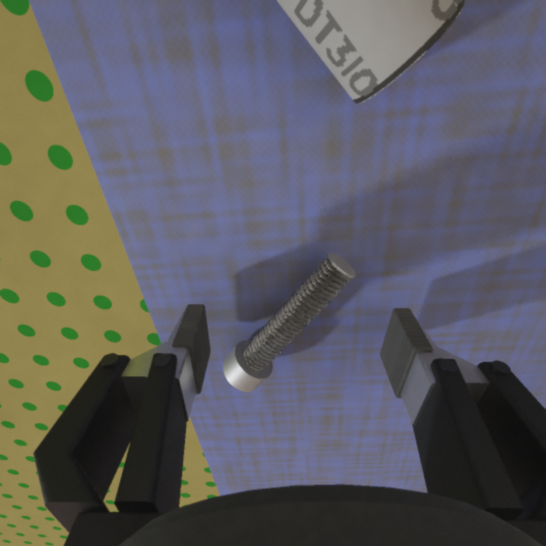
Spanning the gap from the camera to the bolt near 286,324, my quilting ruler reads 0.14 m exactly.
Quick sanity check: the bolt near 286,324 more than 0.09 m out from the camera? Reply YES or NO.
YES.
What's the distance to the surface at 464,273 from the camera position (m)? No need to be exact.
0.14
